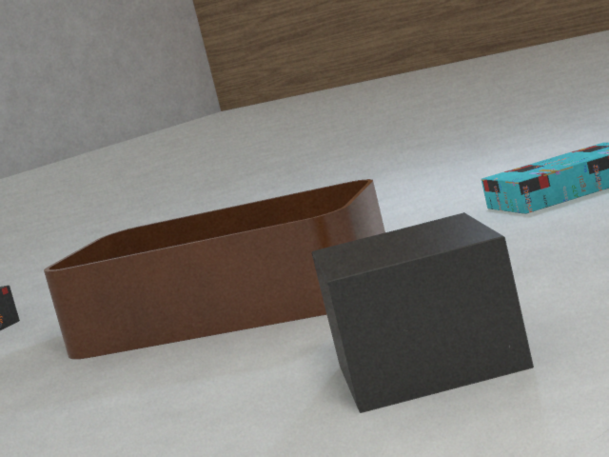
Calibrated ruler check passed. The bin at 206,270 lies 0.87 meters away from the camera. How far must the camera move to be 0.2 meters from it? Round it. That comes to 0.67 meters.
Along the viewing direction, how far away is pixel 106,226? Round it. The depth is 1.72 meters.
